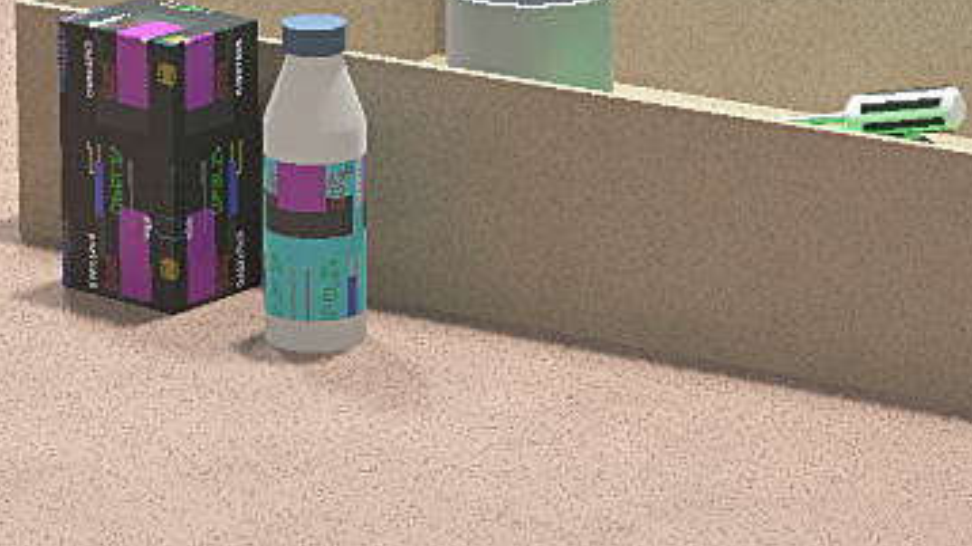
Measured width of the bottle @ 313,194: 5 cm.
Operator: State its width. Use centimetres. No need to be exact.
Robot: 5 cm
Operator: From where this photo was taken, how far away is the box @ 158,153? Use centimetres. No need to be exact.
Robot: 279 cm
